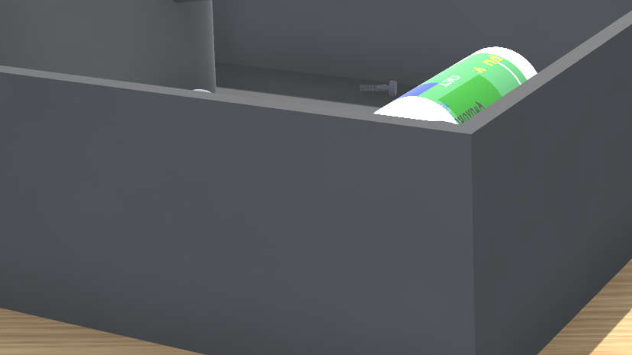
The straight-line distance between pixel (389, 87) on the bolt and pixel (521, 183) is 40 cm.
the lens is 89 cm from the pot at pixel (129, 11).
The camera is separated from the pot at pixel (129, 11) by 89 cm.
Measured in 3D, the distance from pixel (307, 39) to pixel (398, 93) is 8 cm.
